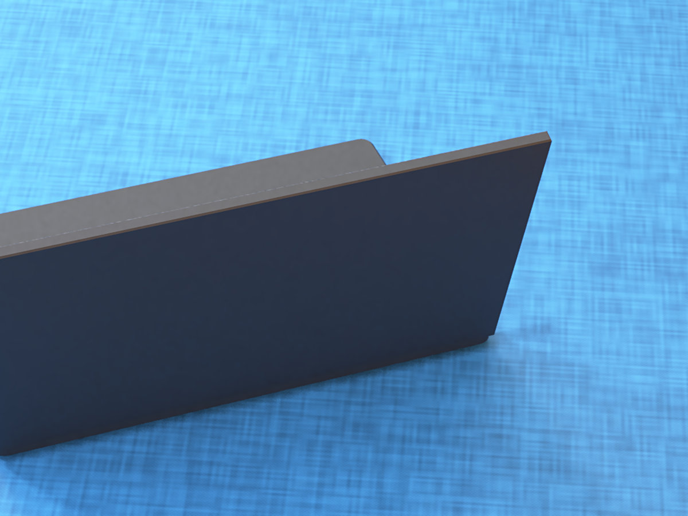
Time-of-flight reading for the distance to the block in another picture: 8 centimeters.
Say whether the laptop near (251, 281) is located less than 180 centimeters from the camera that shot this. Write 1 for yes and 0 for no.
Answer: 1
